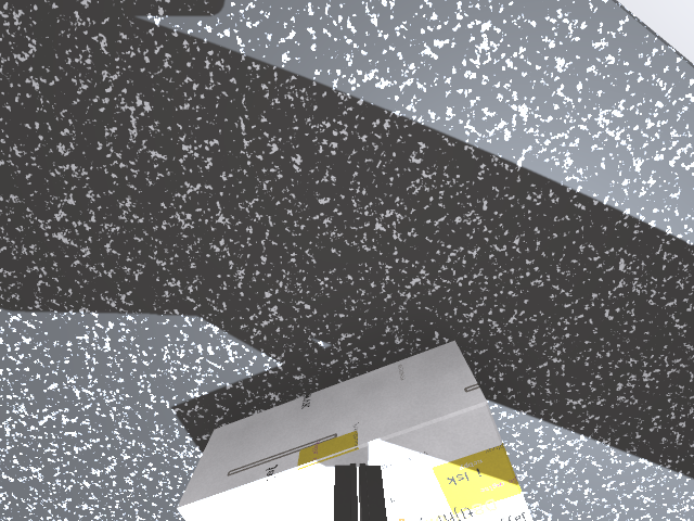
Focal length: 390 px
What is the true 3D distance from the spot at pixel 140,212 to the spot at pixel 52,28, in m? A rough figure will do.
Approx. 0.06 m.
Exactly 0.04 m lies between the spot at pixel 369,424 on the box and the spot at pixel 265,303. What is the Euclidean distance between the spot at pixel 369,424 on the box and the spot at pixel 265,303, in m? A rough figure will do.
0.04 m.
